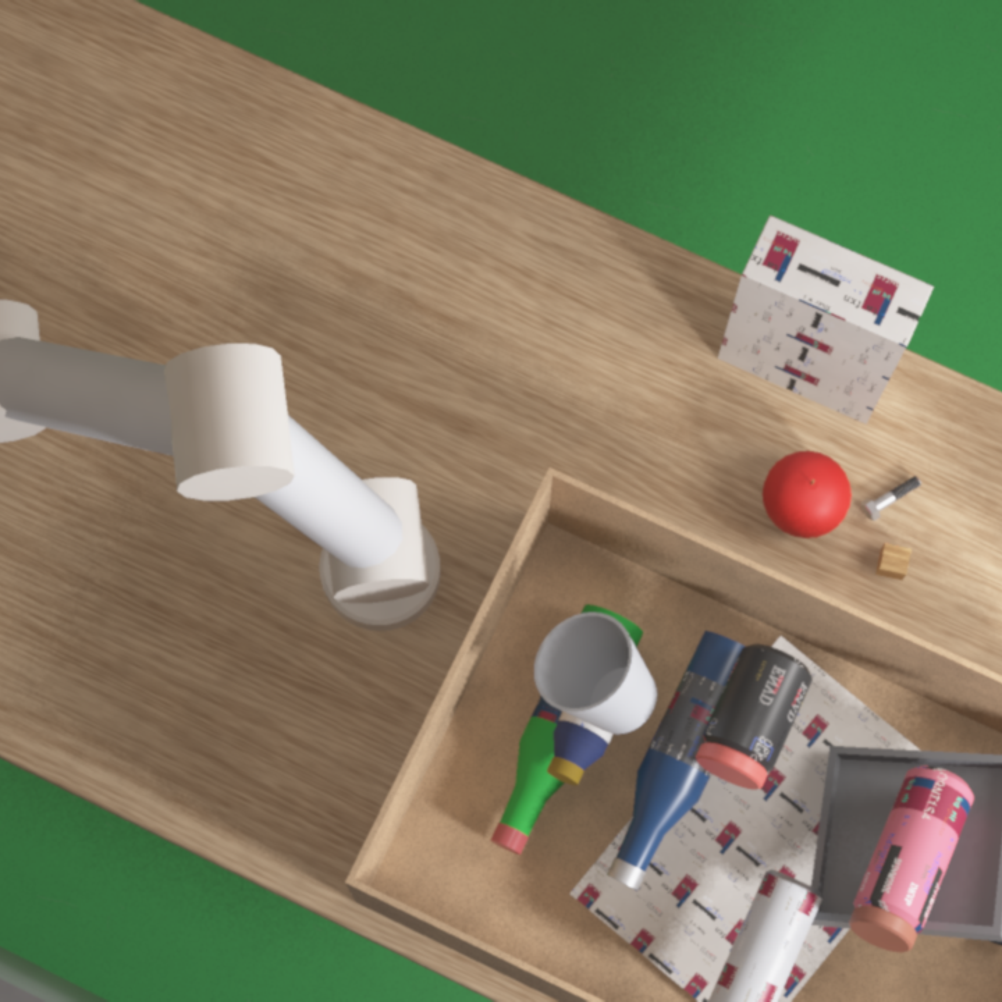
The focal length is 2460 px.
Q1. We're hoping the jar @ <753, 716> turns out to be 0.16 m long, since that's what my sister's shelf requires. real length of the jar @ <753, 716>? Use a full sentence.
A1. The longest visible dimension of the jar @ <753, 716> is 0.12 m.

